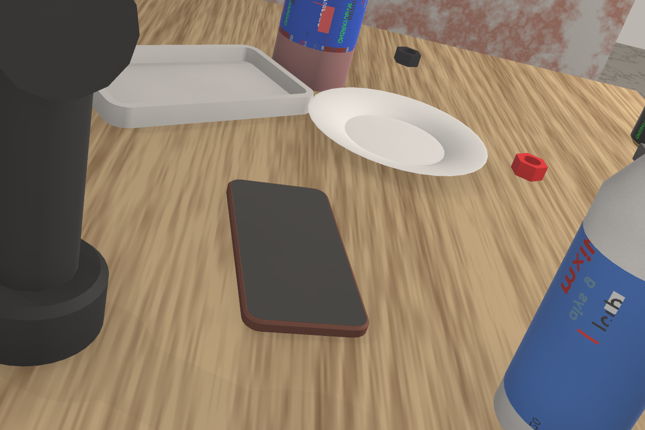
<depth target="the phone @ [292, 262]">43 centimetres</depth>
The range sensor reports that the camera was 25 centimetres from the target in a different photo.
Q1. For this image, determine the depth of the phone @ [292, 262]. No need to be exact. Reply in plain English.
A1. The phone @ [292, 262] is at a depth of 43 centimetres.

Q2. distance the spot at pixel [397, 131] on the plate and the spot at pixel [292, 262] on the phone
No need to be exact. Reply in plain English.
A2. Going straight from the spot at pixel [397, 131] on the plate to the spot at pixel [292, 262] on the phone covers 25 centimetres.

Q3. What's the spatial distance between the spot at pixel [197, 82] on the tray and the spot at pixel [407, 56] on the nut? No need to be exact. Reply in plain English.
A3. Measured in 3D, the distance from the spot at pixel [197, 82] on the tray to the spot at pixel [407, 56] on the nut is 28 centimetres.

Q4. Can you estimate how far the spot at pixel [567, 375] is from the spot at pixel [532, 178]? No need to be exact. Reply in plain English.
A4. In the real scene, the spot at pixel [532, 178] and the spot at pixel [567, 375] are separated by 33 centimetres, point to point.

